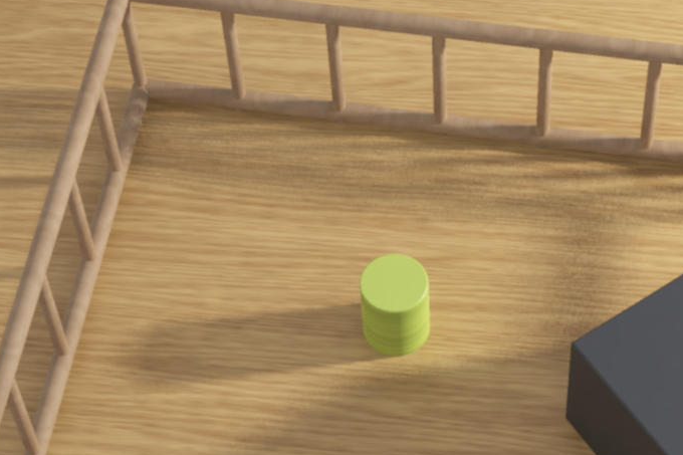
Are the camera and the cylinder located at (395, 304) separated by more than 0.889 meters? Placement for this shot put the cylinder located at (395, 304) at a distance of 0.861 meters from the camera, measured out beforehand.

No.

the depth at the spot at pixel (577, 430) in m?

0.864 meters.

